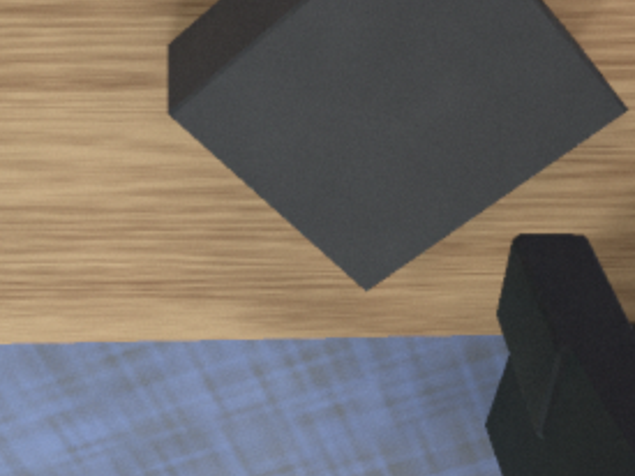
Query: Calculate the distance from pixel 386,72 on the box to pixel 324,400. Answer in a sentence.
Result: The Euclidean distance from pixel 386,72 on the box to pixel 324,400 measures 138 millimeters.
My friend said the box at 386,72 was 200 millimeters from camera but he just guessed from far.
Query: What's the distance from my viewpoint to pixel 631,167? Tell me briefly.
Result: Pixel 631,167 has a depth from the camera of 287 millimeters.
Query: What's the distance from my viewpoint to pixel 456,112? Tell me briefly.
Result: The z-distance from the camera to pixel 456,112 is 228 millimeters.
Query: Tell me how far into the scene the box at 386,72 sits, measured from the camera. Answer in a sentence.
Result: Along the camera's viewing axis, the box at 386,72 is 220 millimeters out.
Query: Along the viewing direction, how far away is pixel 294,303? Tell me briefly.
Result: The distance from the camera to pixel 294,303 is 302 millimeters.
